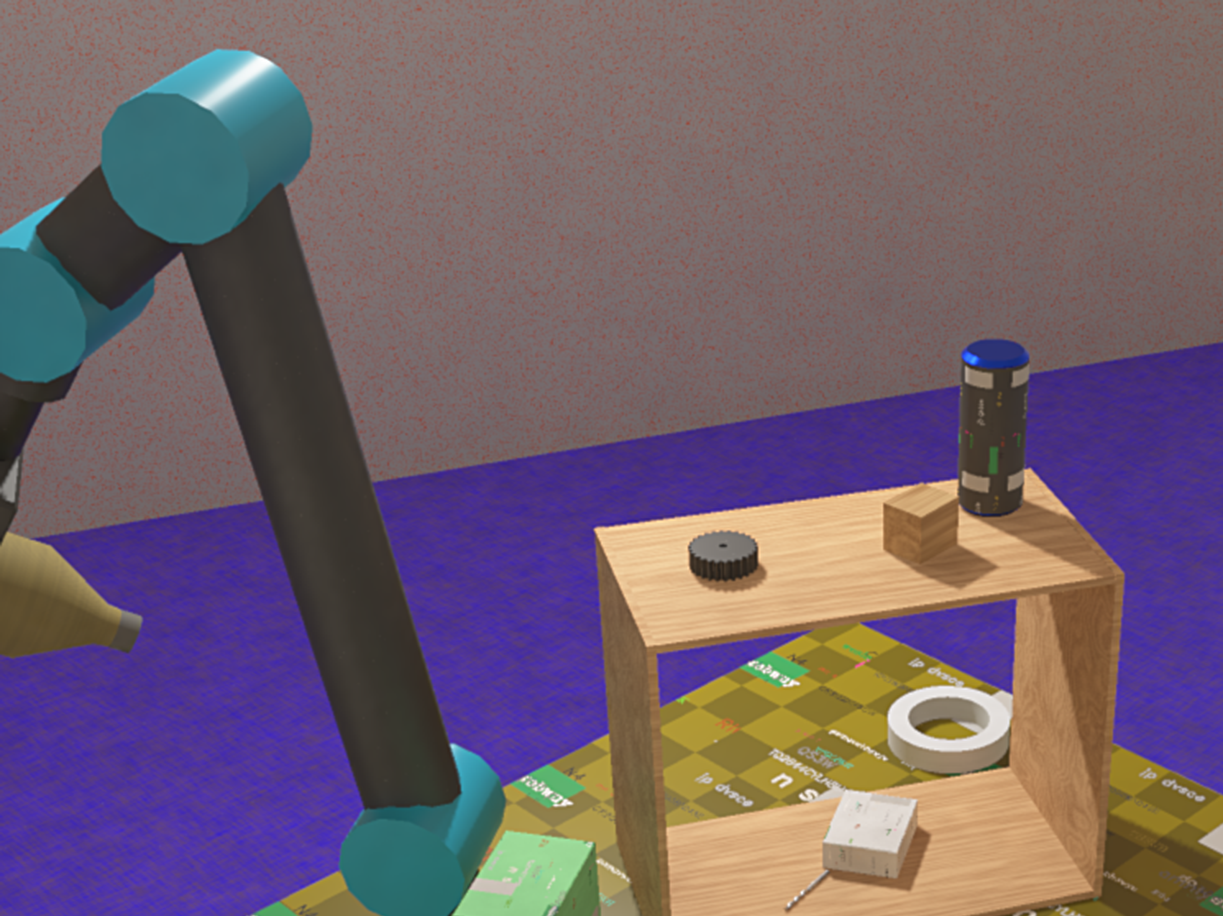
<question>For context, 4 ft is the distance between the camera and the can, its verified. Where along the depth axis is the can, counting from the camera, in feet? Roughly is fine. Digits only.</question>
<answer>4</answer>
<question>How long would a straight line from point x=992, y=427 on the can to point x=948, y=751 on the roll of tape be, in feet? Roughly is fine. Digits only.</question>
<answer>1</answer>
